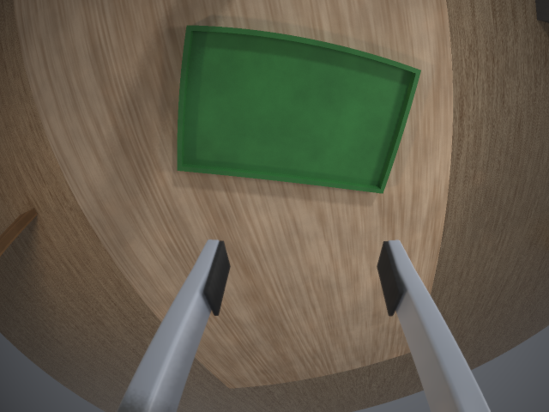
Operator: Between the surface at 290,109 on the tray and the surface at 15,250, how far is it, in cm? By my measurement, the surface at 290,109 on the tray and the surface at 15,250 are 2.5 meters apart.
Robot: 250 cm.
